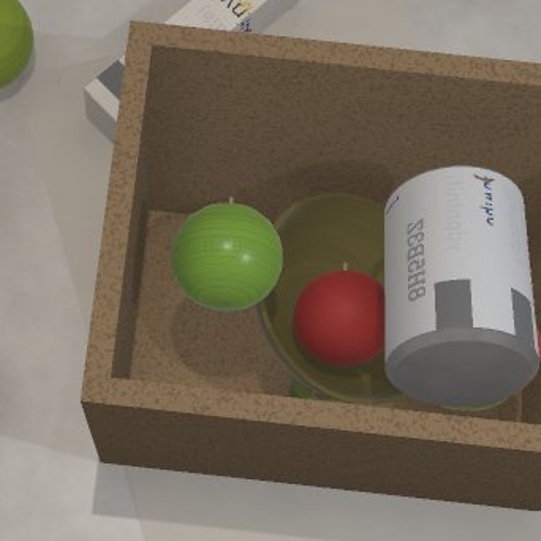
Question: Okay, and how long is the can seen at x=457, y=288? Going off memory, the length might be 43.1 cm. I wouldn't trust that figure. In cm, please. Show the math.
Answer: Distance ≈ 49.7 cm
Endpoints: (461, 165), (461, 405)
Size in pixels = 405 − 165 = 240 px
Focal length ≈ 950 px
Physical size = distance × size in pixels / focal length = 49.7 × 240 / 950 = 12.6 cm
